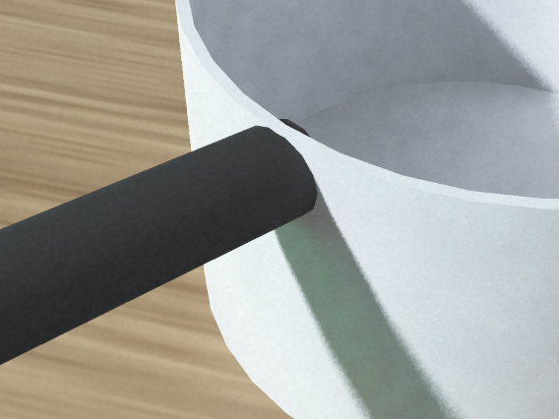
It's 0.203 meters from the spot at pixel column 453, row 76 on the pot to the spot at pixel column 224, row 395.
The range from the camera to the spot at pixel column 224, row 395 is 0.455 meters.
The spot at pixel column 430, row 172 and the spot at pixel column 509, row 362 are 0.167 meters apart.
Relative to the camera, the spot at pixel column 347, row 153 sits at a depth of 0.543 meters.
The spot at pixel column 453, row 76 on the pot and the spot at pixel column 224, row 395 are 0.203 meters apart.
